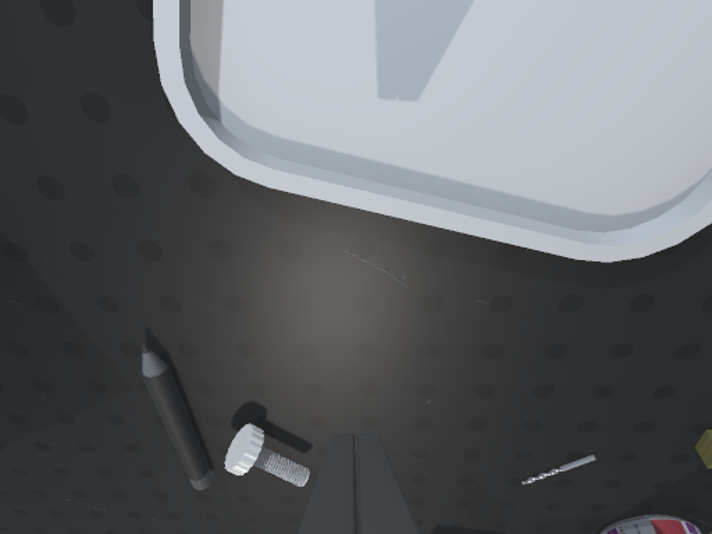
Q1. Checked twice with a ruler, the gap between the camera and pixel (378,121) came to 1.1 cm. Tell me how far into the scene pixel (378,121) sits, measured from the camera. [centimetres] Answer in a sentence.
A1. I think there's been a mix-up: it looks like 16 cm, not 1.1 cm.

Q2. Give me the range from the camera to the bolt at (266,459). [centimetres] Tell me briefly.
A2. Close to 28 cm.

